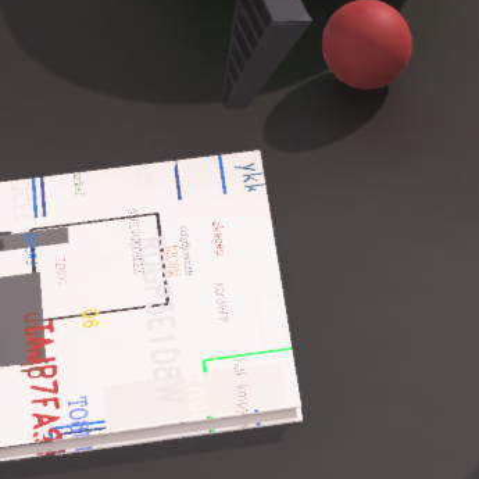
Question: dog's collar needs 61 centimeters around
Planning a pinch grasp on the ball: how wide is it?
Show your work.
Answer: Distance ≈ 127.4 cm
Edge pixels: (322, 44), (411, 44)
Size in the image = 411 − 322 = 89 px
Focal length ≈ 2680 px
Real size = distance × size in the image / focal length = 127.4 × 89 / 2680 = 4.2 cm
